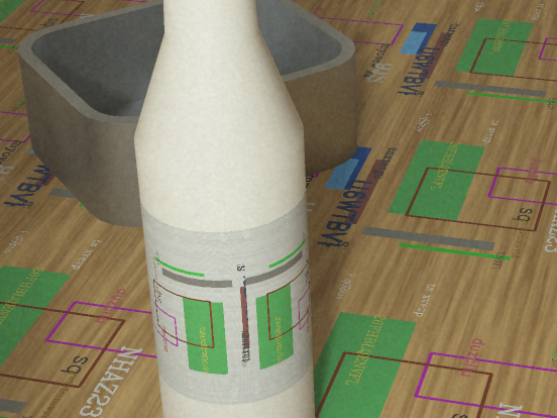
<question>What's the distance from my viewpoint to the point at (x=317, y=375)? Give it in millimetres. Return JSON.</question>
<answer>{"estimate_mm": 631}</answer>
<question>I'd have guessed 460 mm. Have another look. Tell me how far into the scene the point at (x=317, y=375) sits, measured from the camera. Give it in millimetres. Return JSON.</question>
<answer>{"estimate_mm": 631}</answer>
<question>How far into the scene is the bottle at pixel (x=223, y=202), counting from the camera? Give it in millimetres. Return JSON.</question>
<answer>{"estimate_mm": 508}</answer>
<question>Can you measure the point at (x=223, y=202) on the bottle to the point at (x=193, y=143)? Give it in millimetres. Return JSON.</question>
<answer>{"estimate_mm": 23}</answer>
